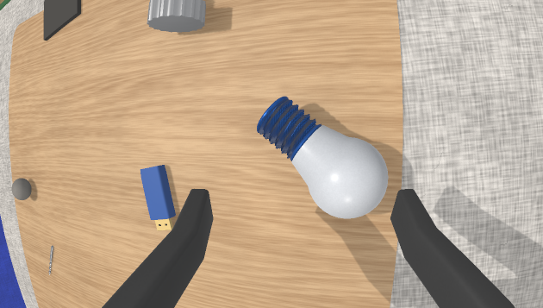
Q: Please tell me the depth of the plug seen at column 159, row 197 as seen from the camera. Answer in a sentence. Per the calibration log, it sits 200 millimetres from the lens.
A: That's given as 200 millimetres.
